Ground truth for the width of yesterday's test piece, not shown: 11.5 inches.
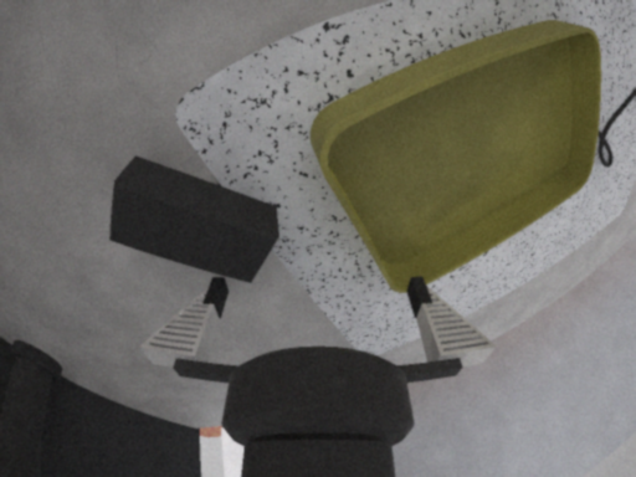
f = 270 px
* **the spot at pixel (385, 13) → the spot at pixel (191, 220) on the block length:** 4.8 inches
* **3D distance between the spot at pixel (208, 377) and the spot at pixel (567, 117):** 10.6 inches
